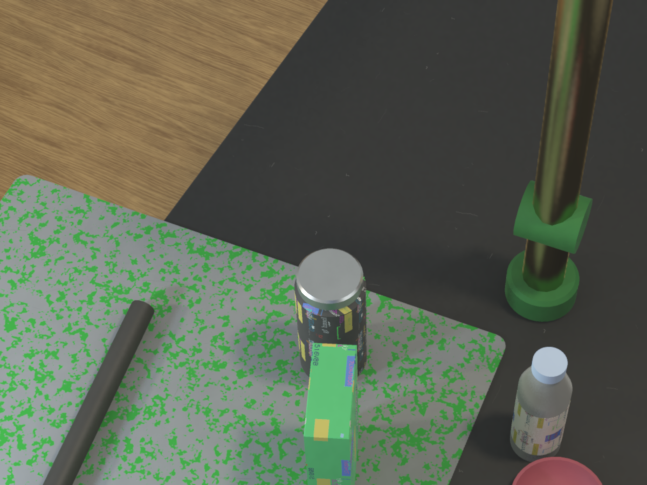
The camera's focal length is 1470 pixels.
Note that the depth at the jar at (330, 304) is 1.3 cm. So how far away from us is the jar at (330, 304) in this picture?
Roughly 1.32 m. The 1.3 cm figure must have the wrong number or unit.
